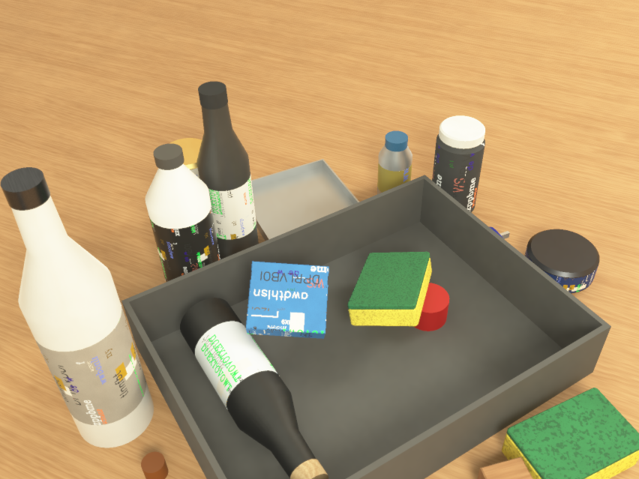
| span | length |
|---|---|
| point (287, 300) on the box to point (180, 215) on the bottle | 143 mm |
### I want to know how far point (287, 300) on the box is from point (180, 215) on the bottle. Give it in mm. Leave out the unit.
143

